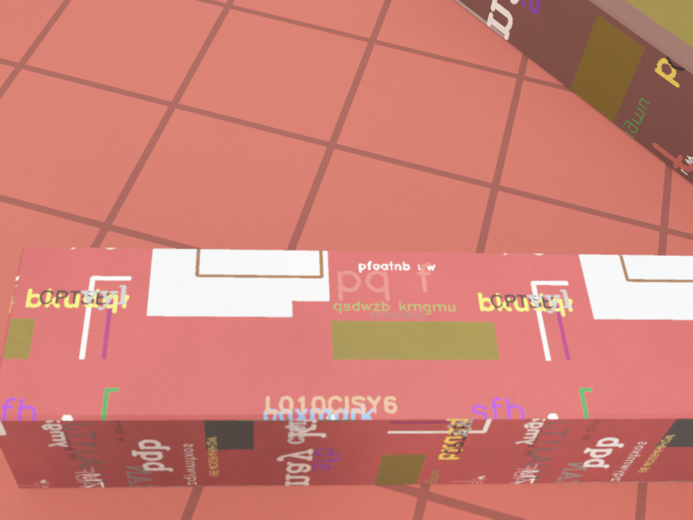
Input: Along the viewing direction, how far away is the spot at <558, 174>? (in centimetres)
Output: 30.2 cm
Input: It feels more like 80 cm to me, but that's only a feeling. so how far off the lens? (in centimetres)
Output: 30.2 cm
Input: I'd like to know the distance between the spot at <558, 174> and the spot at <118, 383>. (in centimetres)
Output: 16 cm
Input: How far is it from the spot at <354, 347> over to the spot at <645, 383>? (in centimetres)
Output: 6.6 cm
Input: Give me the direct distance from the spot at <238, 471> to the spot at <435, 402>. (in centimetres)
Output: 5 cm
